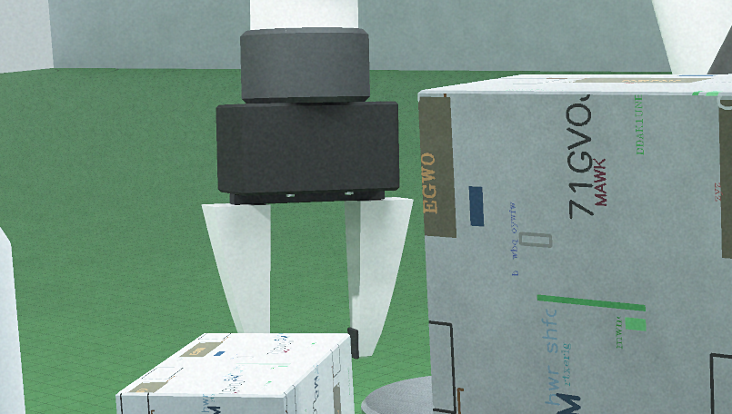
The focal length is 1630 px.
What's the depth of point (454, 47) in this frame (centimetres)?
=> The range from the camera to point (454, 47) is 456.4 cm.
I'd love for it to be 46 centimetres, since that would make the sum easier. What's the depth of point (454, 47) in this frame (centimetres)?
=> The distance from the camera to point (454, 47) is 456.4 cm.
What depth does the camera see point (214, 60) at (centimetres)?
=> The distance between the lens and point (214, 60) is 526 cm.
